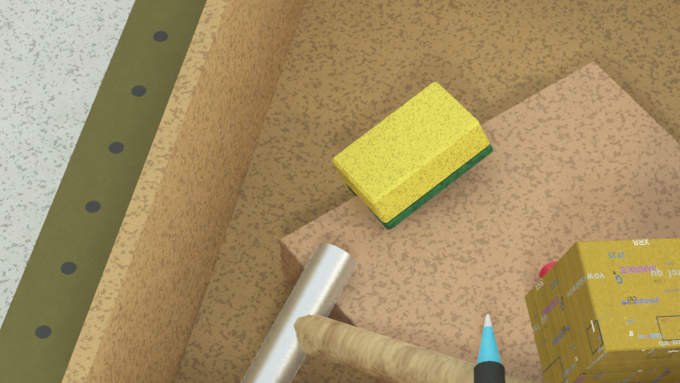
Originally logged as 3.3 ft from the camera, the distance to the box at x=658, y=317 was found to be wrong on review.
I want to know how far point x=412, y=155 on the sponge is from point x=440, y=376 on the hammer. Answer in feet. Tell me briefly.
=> Around 0.6 ft.
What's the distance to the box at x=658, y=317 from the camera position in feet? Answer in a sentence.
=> The box at x=658, y=317 sits about 4.3 ft away.
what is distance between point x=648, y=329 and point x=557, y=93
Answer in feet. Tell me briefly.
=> About 1 ft, straight-line.
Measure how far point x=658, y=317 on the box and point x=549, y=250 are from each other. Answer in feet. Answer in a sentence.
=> My estimate is 0.6 ft.
